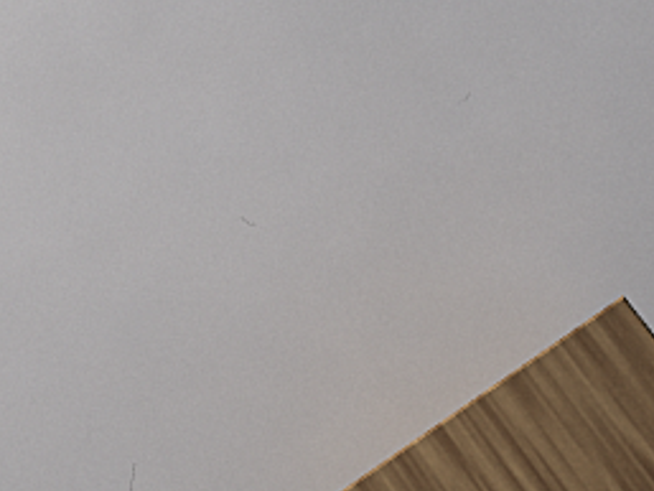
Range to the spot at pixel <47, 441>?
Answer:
246 millimetres.
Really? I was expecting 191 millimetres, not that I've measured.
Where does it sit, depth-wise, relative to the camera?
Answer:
246 millimetres.
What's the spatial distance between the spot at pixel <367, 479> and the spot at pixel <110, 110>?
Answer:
116 millimetres.
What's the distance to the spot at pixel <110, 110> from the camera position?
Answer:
260 millimetres.
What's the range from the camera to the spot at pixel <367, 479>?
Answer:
174 millimetres.
